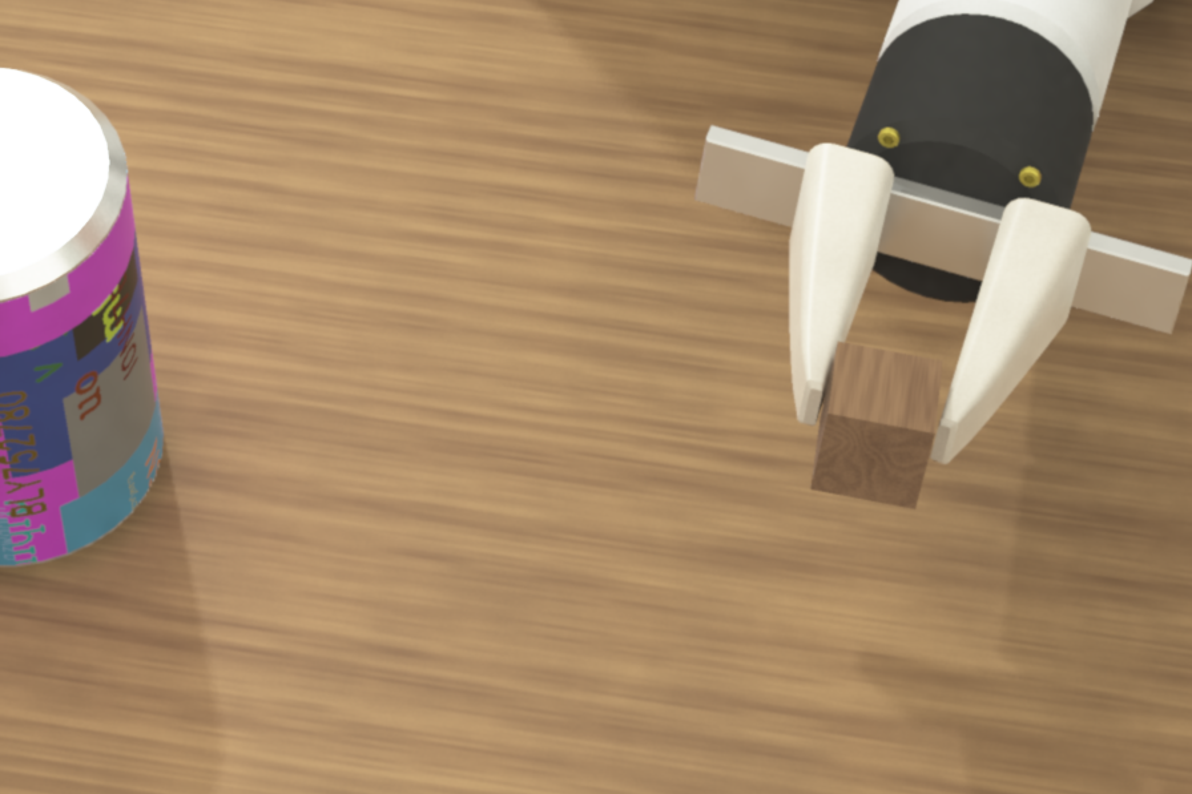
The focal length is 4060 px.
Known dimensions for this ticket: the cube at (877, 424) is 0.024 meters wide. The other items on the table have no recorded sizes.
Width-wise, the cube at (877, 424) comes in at 0.024 meters.
